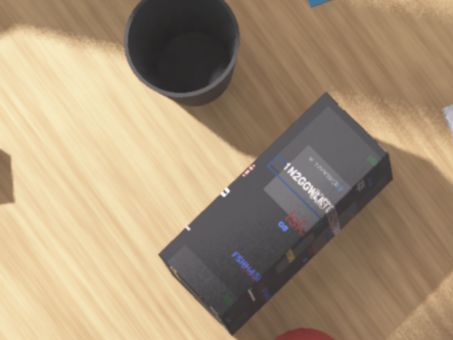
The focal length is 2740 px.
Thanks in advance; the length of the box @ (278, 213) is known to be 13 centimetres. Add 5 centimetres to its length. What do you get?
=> 18 centimetres
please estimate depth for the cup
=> About 158 centimetres
